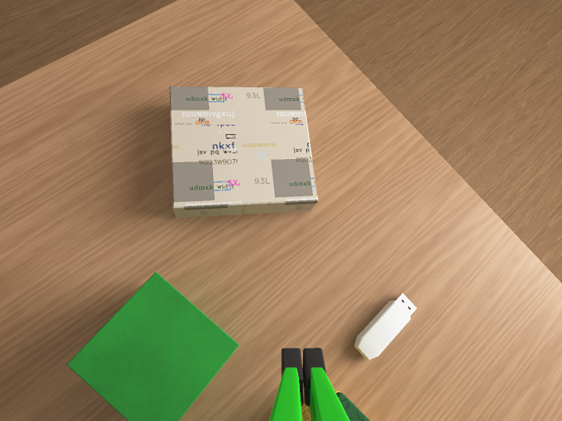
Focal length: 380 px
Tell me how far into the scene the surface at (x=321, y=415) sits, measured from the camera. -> Its depth is about 11.6 centimetres.
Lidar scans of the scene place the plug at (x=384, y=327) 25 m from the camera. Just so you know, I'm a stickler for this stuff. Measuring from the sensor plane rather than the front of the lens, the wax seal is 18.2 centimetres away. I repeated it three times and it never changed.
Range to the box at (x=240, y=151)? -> 25.5 centimetres.
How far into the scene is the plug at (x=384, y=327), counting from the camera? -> That 25 m doesn't fit this picture. I'd estimate 25.2 centimetres.
